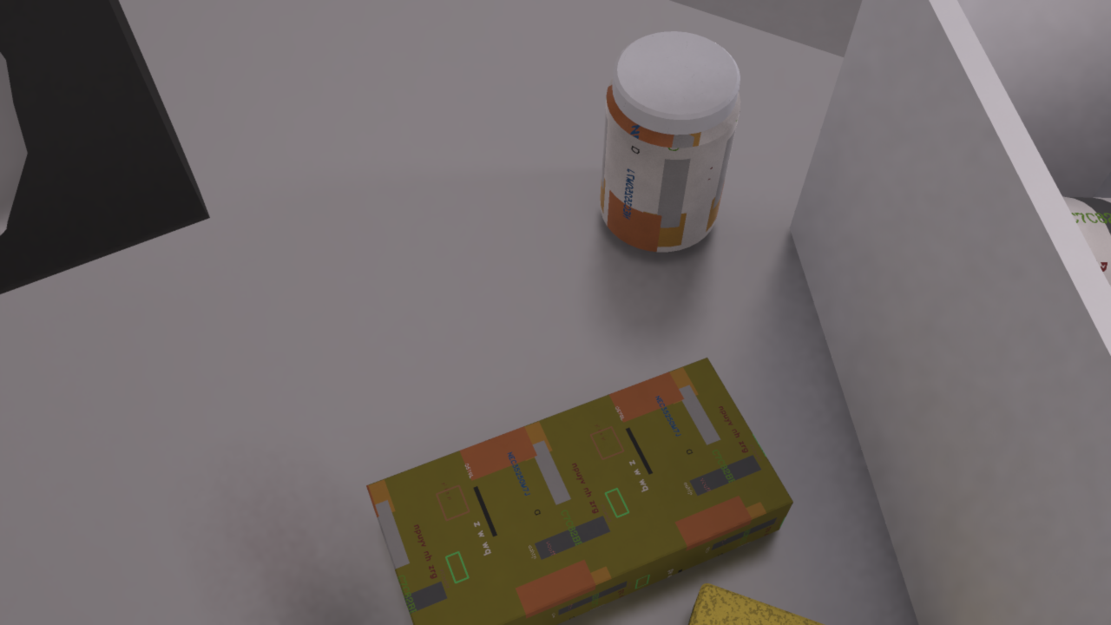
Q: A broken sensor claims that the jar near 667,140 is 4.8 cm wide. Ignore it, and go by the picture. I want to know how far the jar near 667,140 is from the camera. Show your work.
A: True span ≈ 7.1 cm
Edge pixels: (604, 128), (729, 154)
Apparent span = √((729 - 604)² + (154 - 128)²) = 128 px
Focal length ≈ 980 px
Depth = focal length × true span / apparent span = 980 × 7.1 / 128 = 54.4 cm
